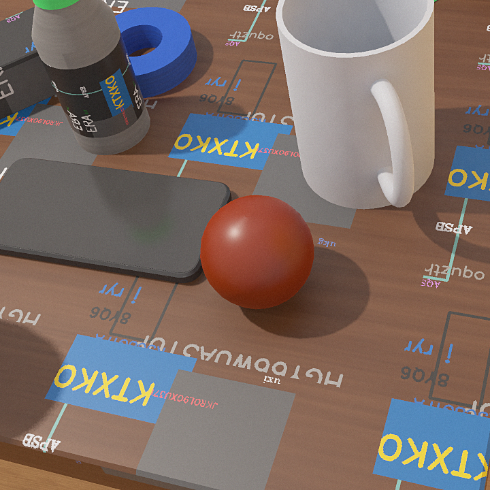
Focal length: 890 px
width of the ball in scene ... 55 mm
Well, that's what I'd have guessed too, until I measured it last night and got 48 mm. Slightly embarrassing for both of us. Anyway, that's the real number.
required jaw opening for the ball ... 48 mm
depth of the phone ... 438 mm
